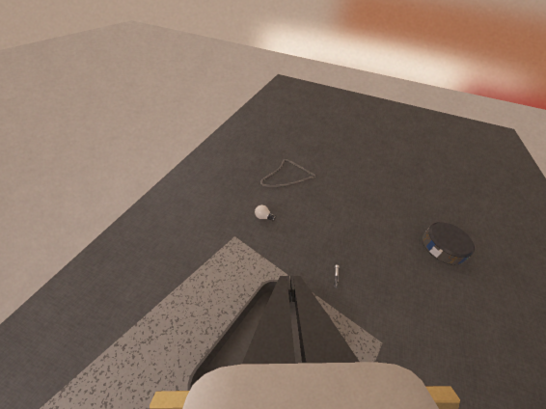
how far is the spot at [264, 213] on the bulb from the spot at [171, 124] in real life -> 227.1 centimeters.
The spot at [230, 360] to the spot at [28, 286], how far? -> 149.7 centimeters.
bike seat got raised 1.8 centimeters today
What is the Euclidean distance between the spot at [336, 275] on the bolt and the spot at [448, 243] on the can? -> 23.3 centimeters.
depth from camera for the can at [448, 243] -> 49.6 centimeters.
